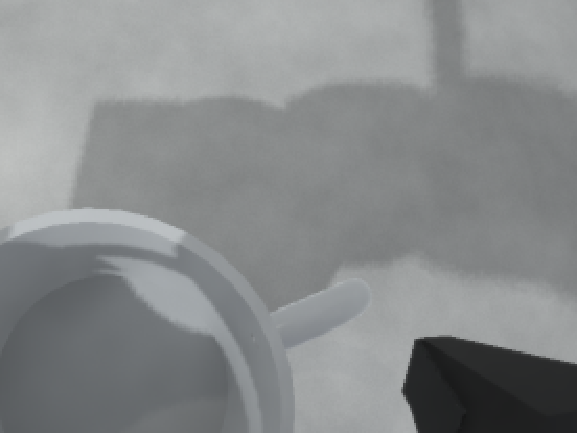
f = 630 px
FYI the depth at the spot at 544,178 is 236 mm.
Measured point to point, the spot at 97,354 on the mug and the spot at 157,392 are 22 mm apart.
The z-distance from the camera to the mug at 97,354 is 182 mm.
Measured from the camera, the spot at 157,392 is 183 mm away.
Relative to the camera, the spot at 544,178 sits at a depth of 236 mm.
